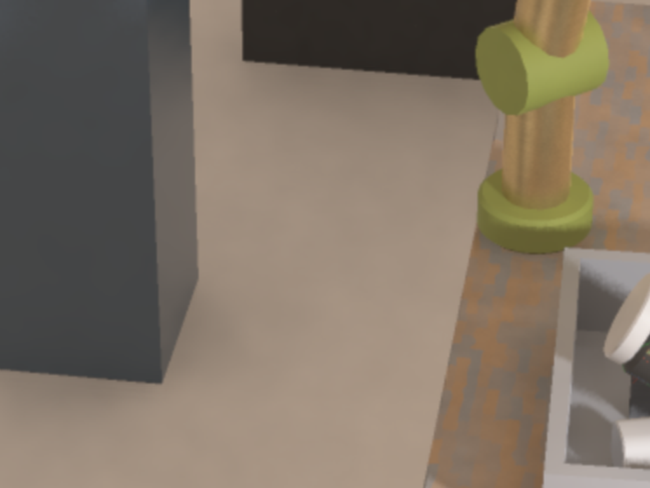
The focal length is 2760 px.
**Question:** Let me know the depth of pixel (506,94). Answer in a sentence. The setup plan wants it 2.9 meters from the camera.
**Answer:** Pixel (506,94) is at a depth of 2.32 meters.

